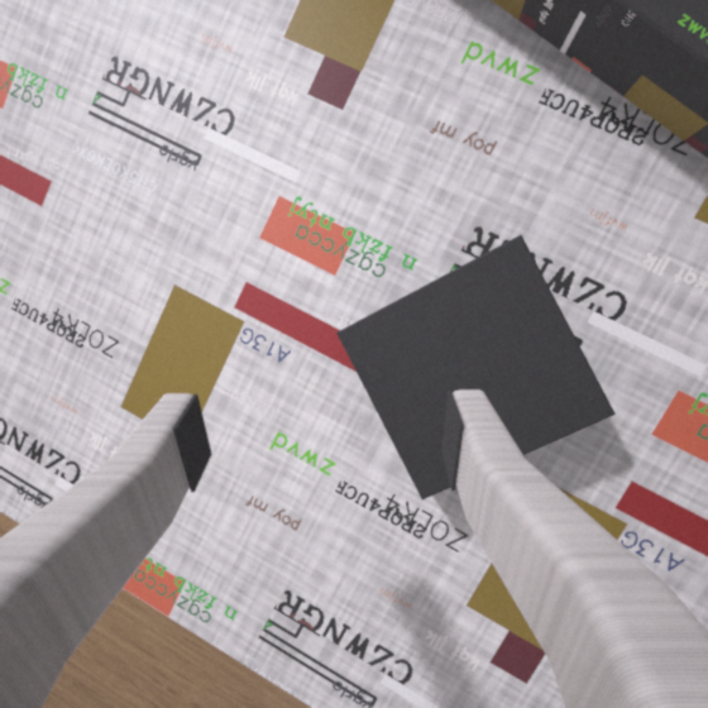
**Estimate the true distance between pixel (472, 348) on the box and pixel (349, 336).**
It's about 45 mm.

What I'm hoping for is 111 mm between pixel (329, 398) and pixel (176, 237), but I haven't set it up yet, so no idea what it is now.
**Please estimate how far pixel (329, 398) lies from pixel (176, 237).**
roughly 102 mm

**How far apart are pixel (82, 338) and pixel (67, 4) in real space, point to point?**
155 mm

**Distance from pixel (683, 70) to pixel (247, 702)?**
It comes to 1406 mm.

